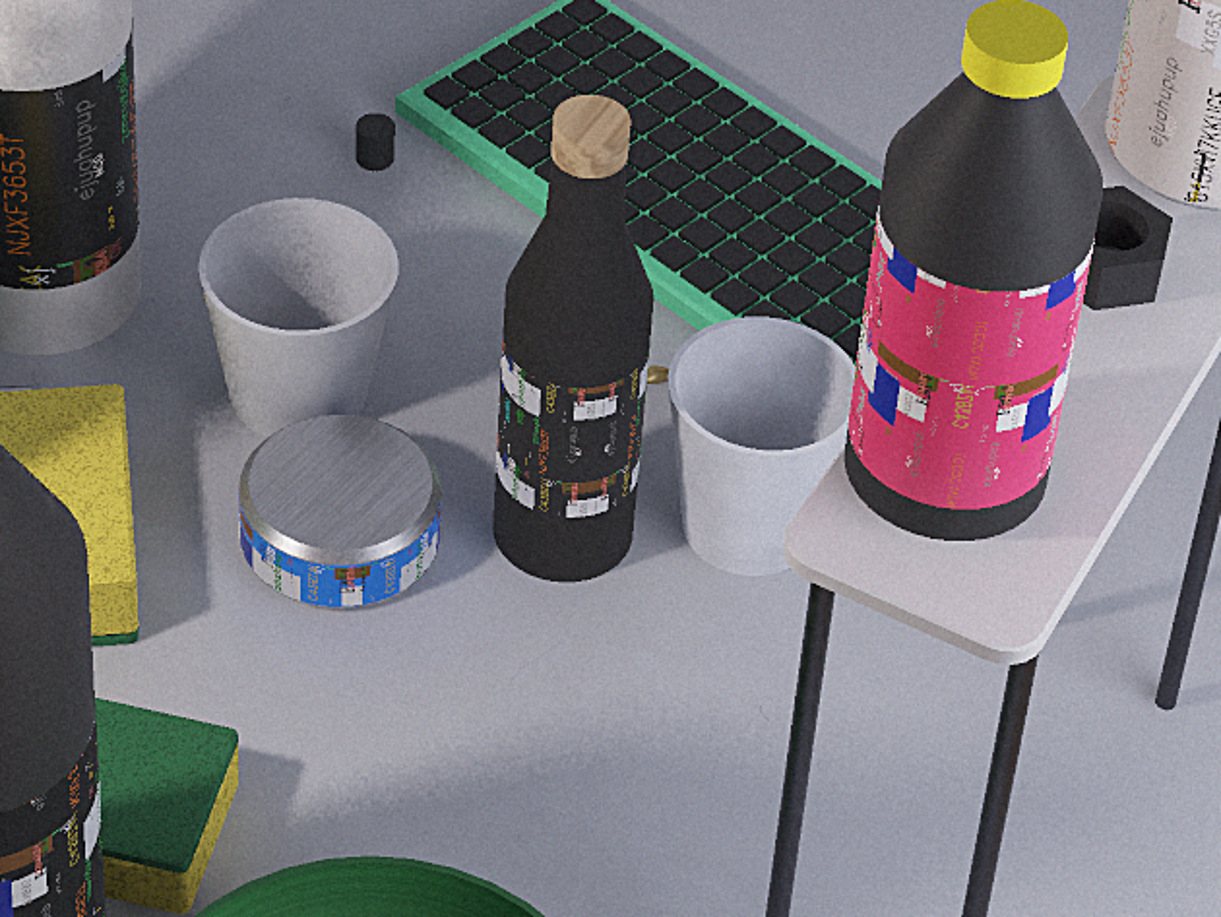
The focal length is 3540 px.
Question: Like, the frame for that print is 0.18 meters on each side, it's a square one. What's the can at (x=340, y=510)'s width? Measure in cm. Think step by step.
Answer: Depth ≈ 147.3 cm
Opposite edges: (239, 511), (438, 511)
Size in pixels = 438 - 239 = 199 px
Physical size = depth · size in pixels / focal length = 147.3 · 199 / 3540 = 8.3 cm
